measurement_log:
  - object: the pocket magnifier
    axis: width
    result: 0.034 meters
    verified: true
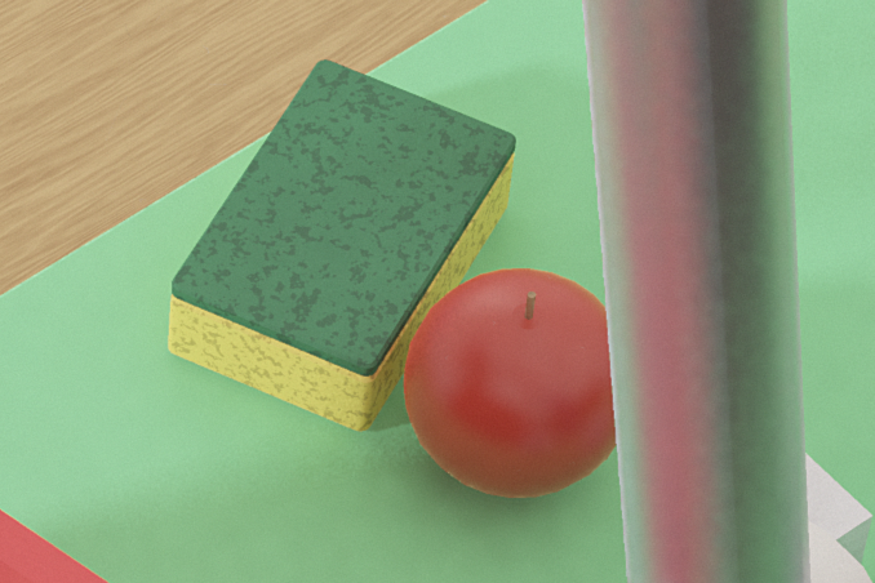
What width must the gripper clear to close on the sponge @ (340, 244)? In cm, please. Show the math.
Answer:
Distance from the camera ~ 169.5 cm
Opposite edges: (239, 179), (436, 302)
Size in pixels = sqrt((436 - 239)**2 + (302 - 179)**2) = 232 px
Focal length ~ 5530 px
Actual size = distance from the camera * size in pixels / focal length = 169.5 * 232 / 5530 = 7.1 cm
